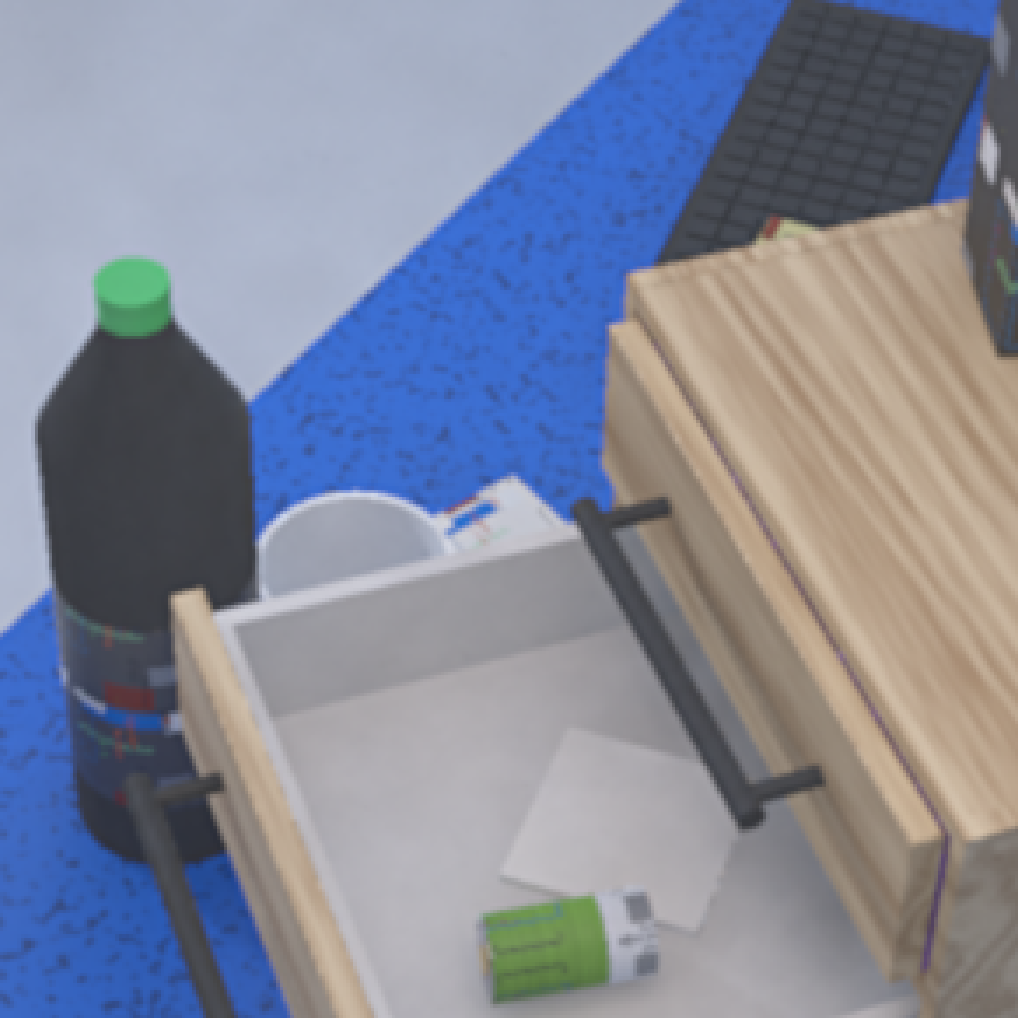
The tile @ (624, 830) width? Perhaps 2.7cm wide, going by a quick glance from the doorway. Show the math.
Distance ≈ 117.9 cm
Edge pixels: (533, 803), (724, 858)
Apparent span = √((724 - 533)² + (858 - 803)²) = 199 px
Focal length ≈ 3070 px
True span = distance × apparent span / focal length = 117.9 × 199 / 3070 = 7.6 cm
